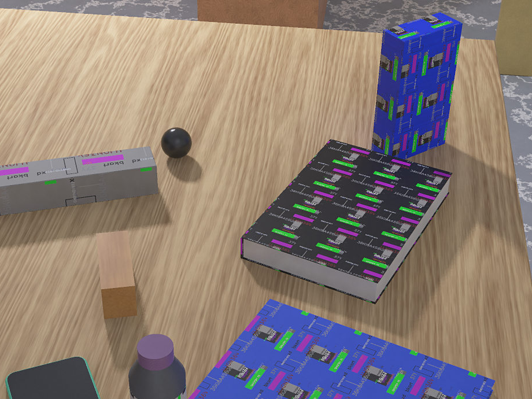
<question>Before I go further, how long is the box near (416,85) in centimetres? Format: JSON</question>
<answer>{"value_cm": 17.4}</answer>
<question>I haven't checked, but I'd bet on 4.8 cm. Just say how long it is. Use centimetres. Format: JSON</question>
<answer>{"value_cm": 17.4}</answer>
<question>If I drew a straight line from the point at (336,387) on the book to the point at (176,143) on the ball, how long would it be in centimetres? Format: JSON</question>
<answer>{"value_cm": 42.8}</answer>
